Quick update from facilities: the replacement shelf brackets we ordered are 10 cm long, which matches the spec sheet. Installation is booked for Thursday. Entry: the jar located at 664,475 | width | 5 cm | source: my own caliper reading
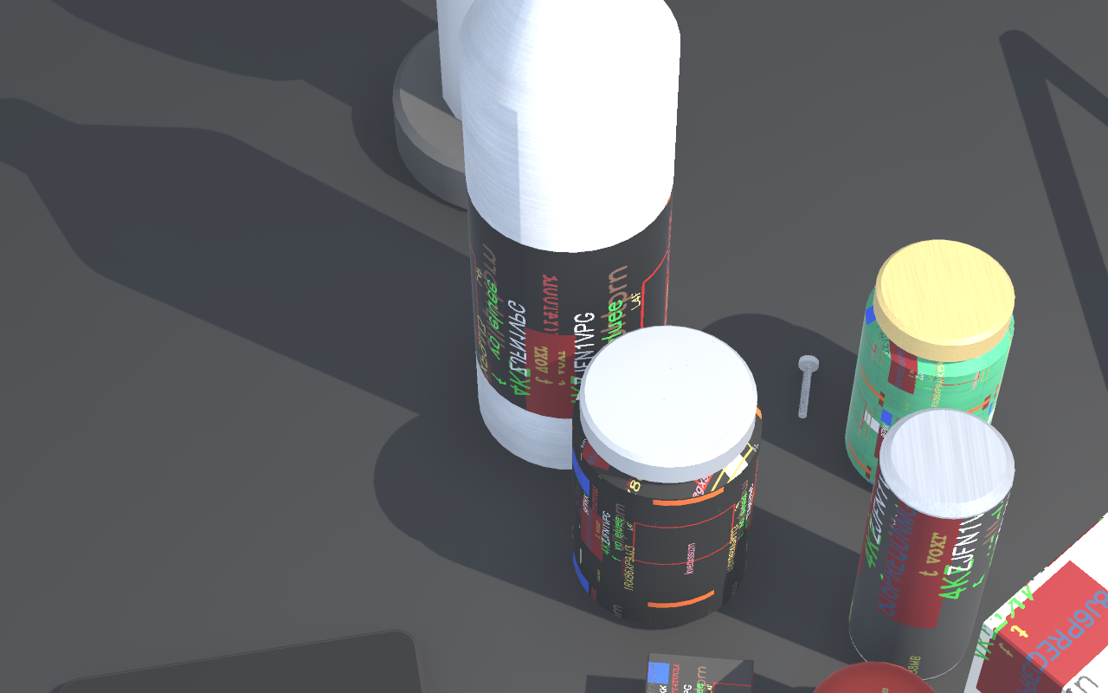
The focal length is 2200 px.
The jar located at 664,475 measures 5 cm across.
